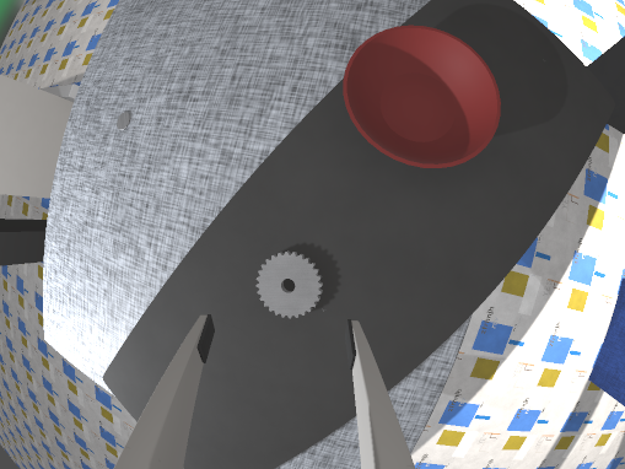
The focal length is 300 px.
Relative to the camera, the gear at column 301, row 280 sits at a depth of 246 mm.
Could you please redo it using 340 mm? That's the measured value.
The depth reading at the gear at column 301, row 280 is 340 mm.
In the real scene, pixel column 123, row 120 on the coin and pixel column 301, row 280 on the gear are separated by 383 mm, point to point.
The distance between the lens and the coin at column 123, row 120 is 401 mm.
